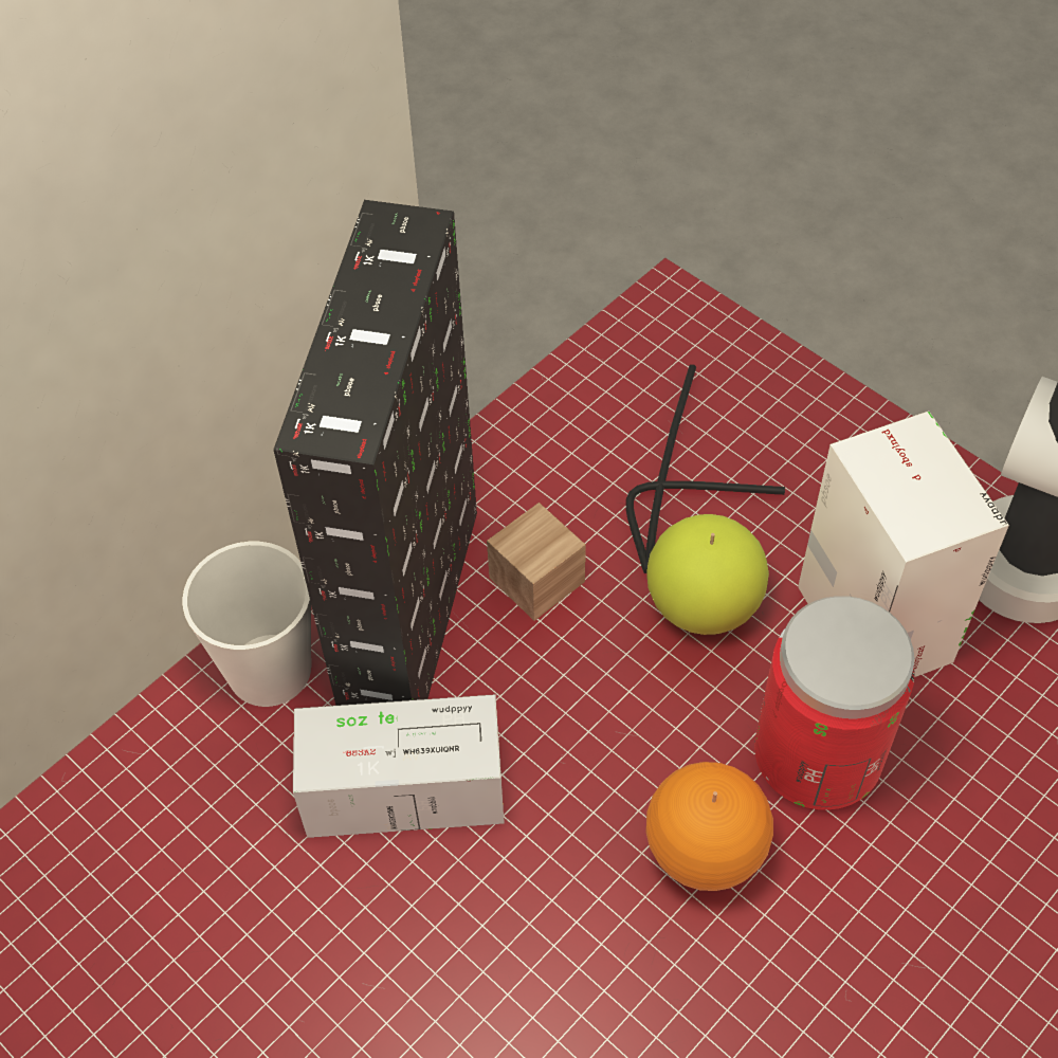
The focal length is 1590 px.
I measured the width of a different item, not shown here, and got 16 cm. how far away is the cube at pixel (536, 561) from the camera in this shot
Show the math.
True size ~ 6.6 cm
Opposite edges: (504, 528), (569, 593)
Apparent size = sqrt((569 - 504)**2 + (593 - 528)**2) = 92 px
Distance from the camera = focal length * true size / apparent size = 1590 * 6.6 / 92 = 114.1 cm
